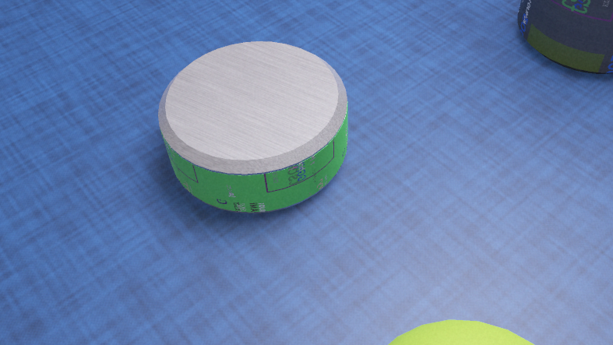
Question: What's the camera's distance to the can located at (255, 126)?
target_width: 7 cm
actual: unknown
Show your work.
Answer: Actual span: about 8.1 cm
Endpoints: (160, 127), (347, 127)
Apparent span = 347 - 160 = 187 px
Focal length: about 630 px
Distance = focal length * actual span / apparent span = 630 * 8.1 / 187 = 27.3 cm
